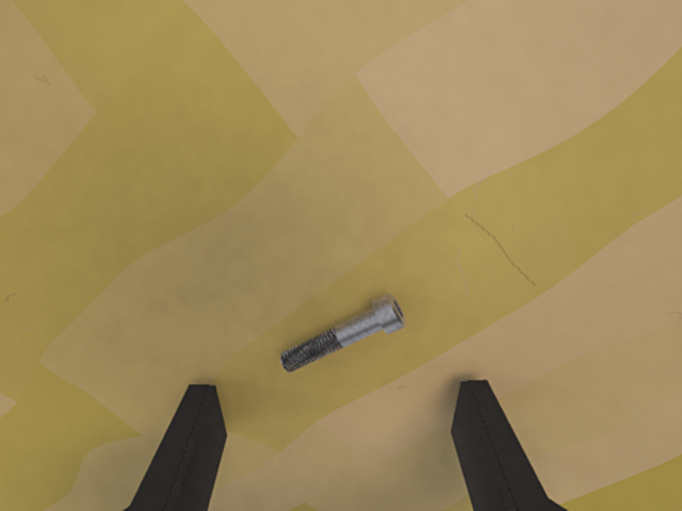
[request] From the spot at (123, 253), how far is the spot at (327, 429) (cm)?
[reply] 8.1 cm
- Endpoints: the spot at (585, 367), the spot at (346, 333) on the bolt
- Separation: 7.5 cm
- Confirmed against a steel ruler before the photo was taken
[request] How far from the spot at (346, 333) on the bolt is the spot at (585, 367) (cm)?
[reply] 7.5 cm
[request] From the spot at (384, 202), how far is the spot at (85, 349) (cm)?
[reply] 9 cm
